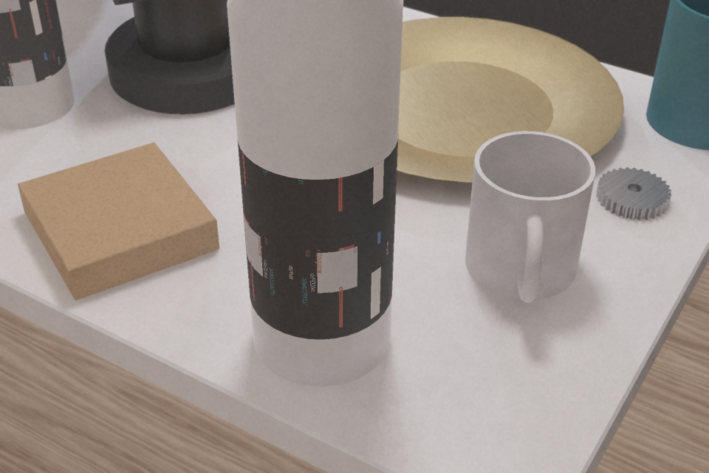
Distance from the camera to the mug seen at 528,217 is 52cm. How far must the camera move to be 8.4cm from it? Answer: 43.6cm
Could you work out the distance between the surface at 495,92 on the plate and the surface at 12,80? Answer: 32.2cm
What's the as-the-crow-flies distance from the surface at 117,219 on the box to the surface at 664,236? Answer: 31.3cm
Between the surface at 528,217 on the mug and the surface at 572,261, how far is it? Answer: 5.1cm
